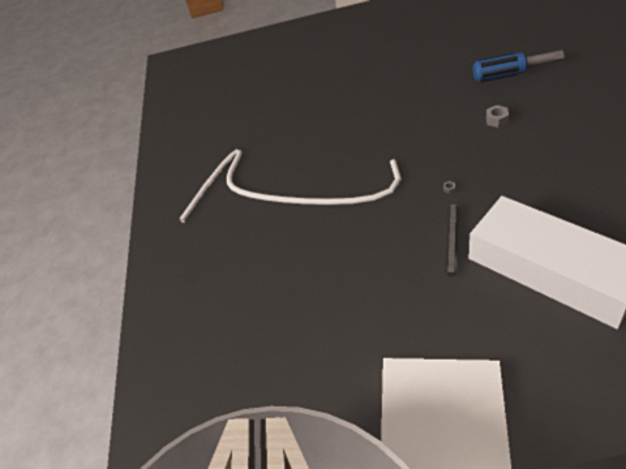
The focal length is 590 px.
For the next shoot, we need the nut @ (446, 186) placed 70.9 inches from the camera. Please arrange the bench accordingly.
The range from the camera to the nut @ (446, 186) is 21.4 inches.
